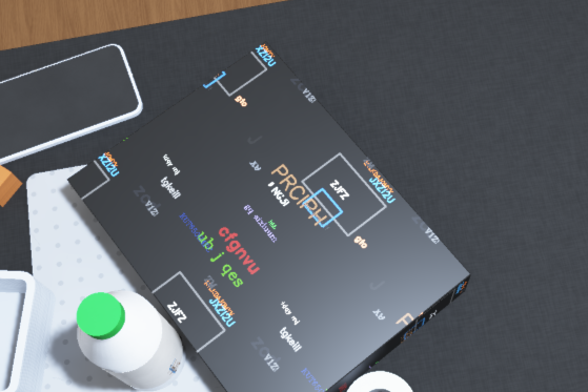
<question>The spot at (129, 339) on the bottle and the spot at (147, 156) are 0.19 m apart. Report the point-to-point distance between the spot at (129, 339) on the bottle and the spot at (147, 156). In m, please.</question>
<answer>0.19</answer>
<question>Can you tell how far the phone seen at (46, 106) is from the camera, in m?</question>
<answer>0.885</answer>
